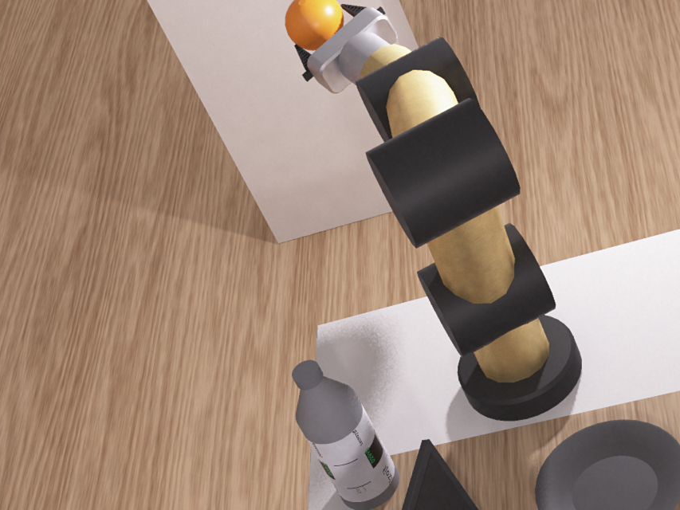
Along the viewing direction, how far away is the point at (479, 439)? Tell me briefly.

About 1.69 m from the camera.

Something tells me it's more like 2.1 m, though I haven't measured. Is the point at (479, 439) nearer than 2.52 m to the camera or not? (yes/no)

Yes.

